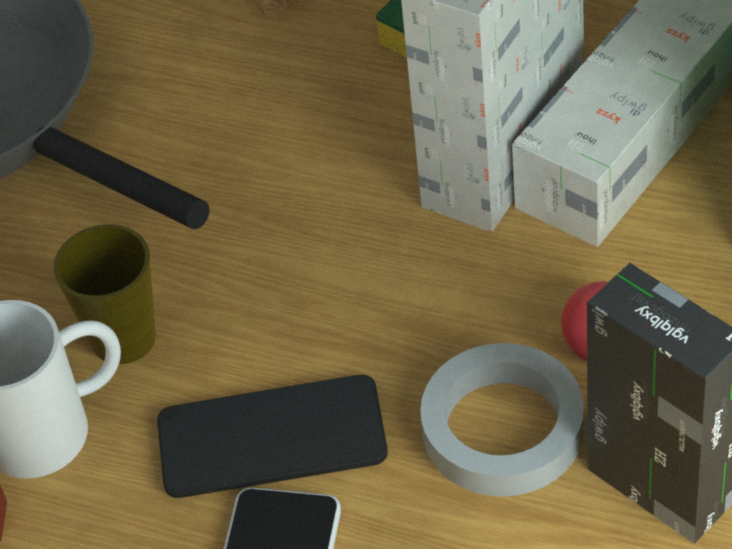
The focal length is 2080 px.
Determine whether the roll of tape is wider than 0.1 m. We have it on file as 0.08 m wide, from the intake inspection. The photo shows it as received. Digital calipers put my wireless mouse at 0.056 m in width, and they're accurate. No.
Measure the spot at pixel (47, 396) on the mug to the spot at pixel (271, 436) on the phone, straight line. Approx. 0.12 m.
